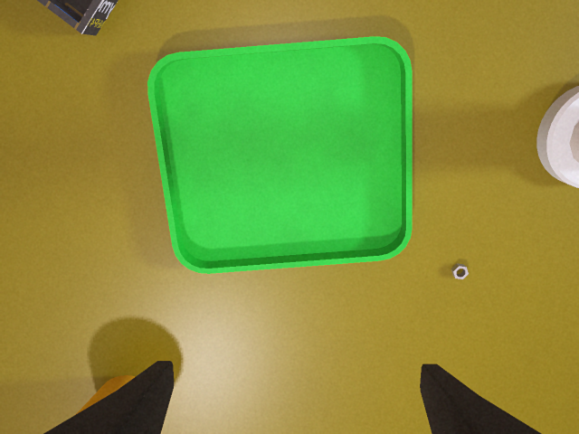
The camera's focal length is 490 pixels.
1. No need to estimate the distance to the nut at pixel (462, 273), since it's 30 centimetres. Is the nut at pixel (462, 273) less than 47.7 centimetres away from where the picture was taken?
yes
